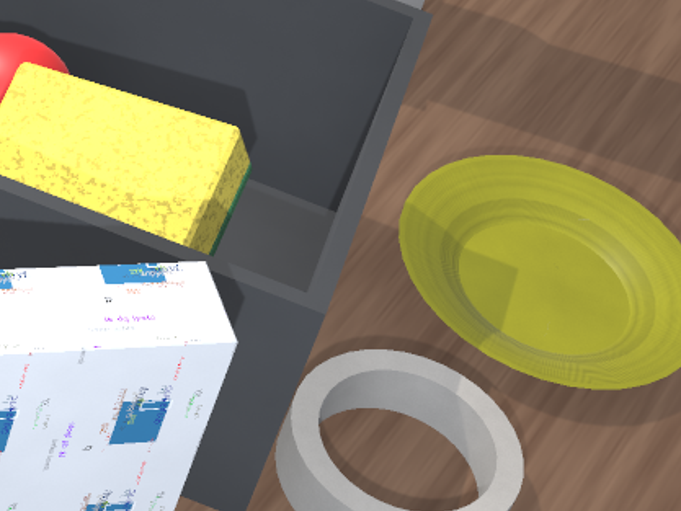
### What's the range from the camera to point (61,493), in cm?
92.1

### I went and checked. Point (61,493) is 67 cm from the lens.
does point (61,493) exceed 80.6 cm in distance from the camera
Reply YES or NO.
NO

